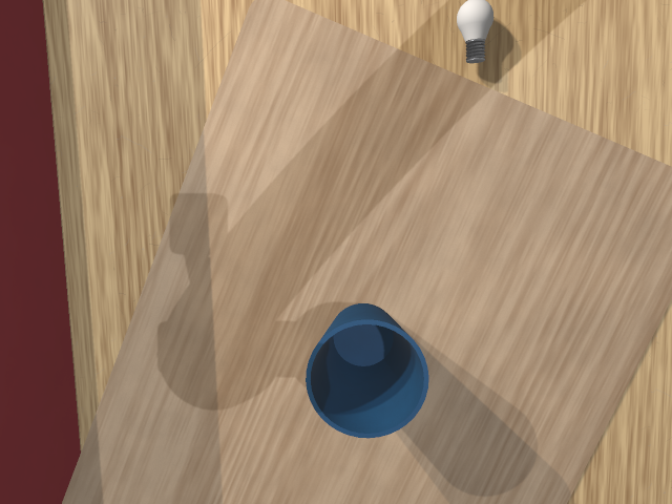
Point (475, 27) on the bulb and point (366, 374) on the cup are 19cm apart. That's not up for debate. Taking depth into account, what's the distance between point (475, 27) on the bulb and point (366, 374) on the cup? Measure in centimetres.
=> 19
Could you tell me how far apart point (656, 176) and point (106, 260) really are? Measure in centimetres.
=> 30.9
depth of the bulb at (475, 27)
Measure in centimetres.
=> 27.3
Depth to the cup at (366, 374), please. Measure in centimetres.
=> 29.8
